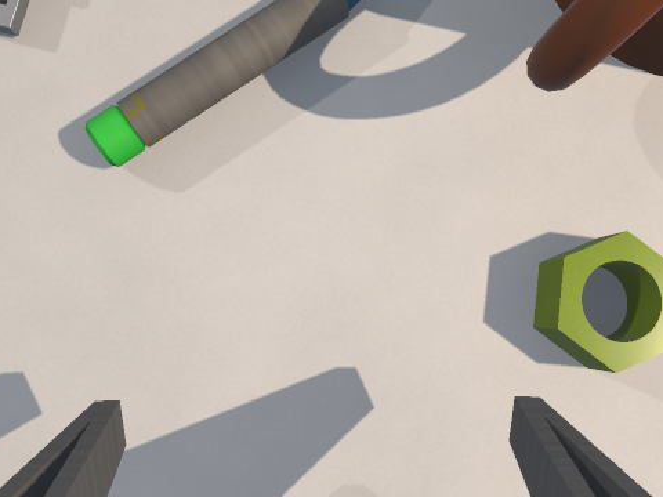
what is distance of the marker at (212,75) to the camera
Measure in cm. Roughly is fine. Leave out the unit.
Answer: 13
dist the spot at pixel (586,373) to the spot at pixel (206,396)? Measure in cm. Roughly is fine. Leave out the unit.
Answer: 9
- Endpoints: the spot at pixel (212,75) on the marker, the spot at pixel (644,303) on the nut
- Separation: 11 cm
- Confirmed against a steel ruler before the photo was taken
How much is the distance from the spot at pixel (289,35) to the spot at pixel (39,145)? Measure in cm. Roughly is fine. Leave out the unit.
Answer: 6
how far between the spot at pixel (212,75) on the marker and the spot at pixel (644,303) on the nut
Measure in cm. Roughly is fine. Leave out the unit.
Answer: 11
